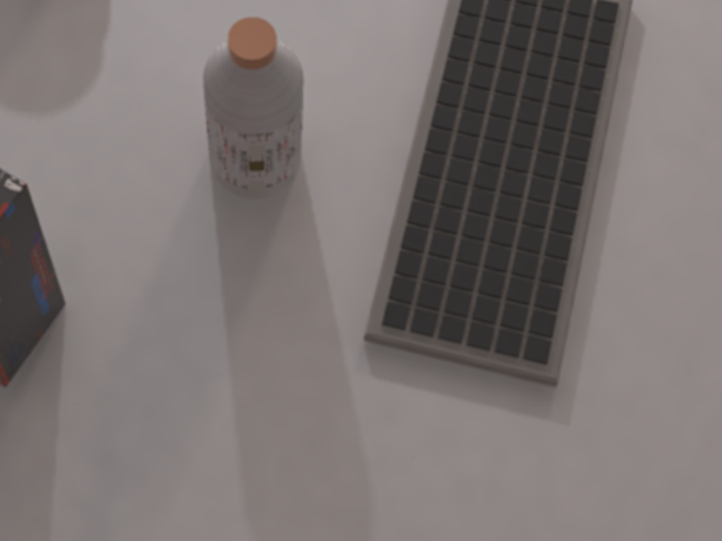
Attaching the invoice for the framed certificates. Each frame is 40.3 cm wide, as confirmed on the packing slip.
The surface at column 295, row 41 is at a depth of 119.6 cm.
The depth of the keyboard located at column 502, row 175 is 114.9 cm.
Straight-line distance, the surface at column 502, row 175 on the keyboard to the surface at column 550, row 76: 8.7 cm.
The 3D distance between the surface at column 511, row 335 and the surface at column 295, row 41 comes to 27.1 cm.
